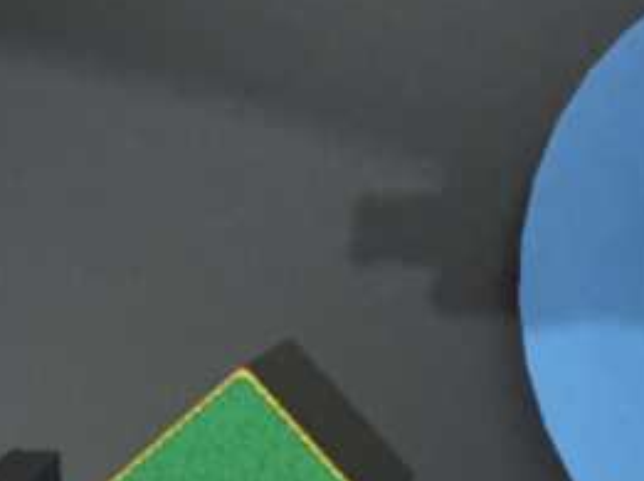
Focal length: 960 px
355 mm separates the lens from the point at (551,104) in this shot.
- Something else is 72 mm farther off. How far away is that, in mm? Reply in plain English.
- It works out to 427 mm.
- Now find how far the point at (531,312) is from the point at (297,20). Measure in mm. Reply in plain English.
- Straight line: 134 mm.
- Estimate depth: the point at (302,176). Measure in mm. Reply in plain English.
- The depth is 347 mm.
